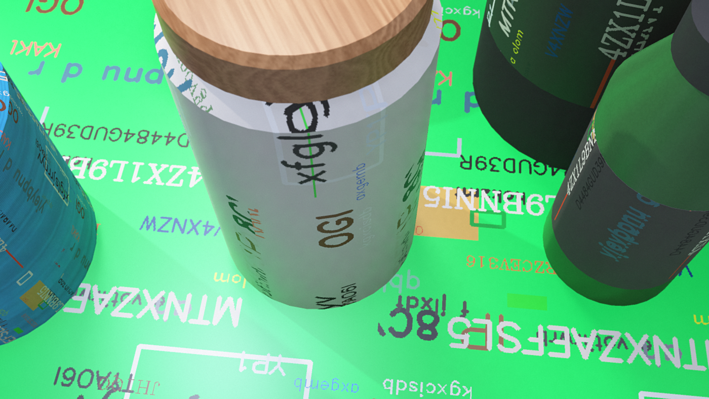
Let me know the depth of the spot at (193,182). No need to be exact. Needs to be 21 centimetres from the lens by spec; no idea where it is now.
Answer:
28 centimetres.
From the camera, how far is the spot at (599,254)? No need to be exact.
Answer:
23 centimetres.
